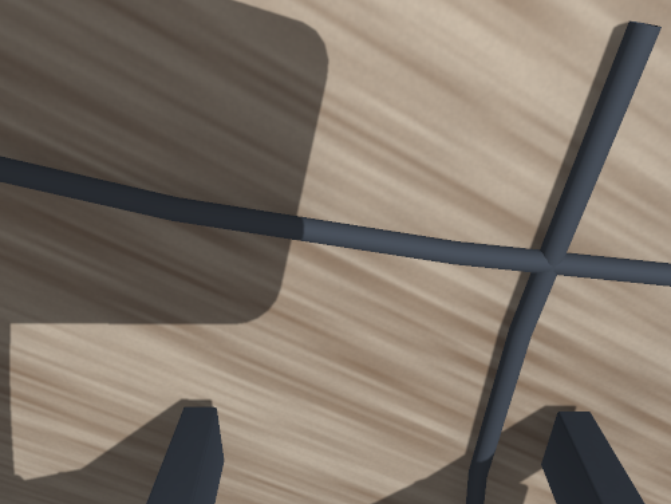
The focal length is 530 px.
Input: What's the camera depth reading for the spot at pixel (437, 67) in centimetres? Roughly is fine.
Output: approximately 7 centimeters
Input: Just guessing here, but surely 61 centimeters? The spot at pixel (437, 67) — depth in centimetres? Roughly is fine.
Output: approximately 7 centimeters
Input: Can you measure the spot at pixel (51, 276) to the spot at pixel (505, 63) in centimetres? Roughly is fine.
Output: approximately 8 centimeters
